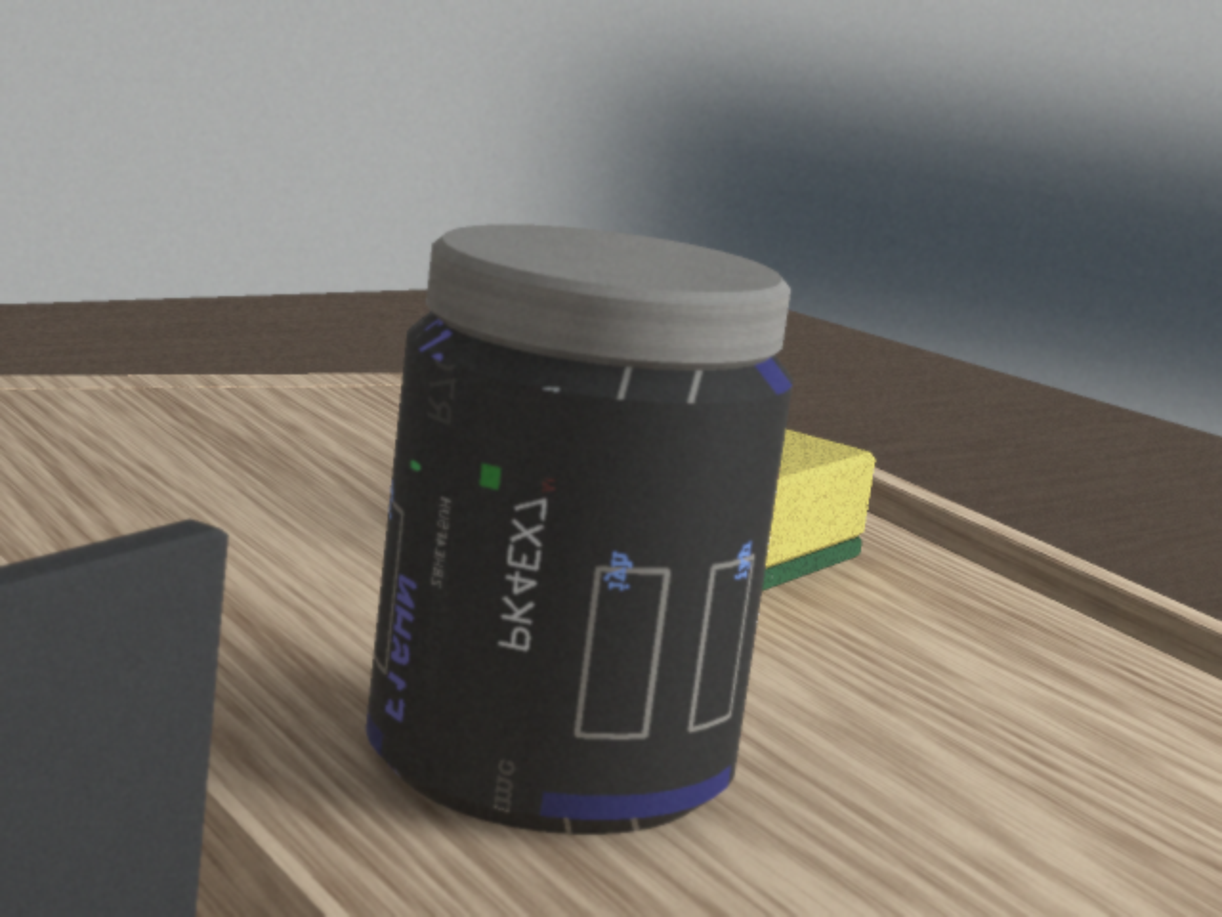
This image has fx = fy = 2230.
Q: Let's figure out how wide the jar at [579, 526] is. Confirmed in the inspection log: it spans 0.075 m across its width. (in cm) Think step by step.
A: Real span ~ 7.5 cm, as given
There's nothing to calculate: the width is 7.5 cm.
